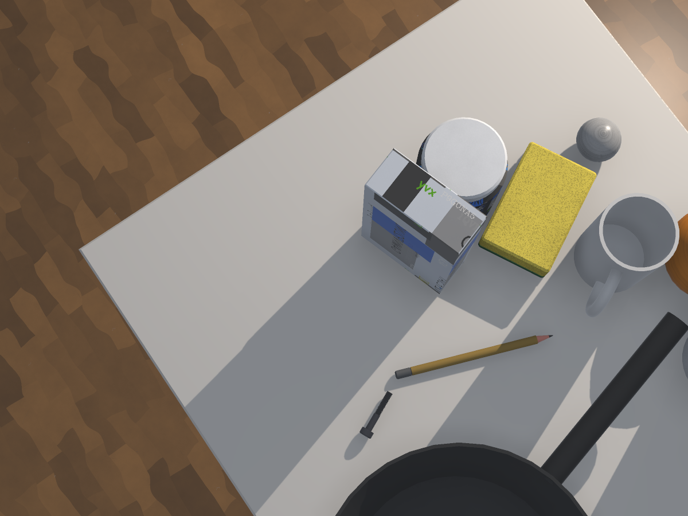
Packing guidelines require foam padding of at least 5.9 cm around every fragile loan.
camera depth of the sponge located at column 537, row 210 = 98.7 cm
